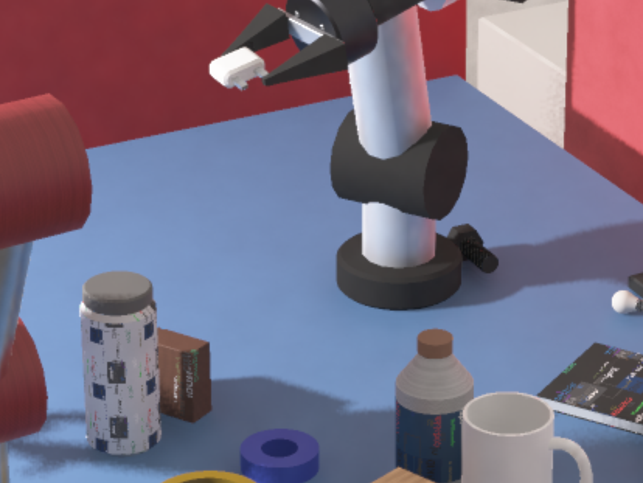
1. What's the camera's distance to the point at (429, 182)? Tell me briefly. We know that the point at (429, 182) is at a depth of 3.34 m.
The camera is 3.34 m from the point at (429, 182).
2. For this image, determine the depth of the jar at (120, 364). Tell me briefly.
It's 3.05 m away.
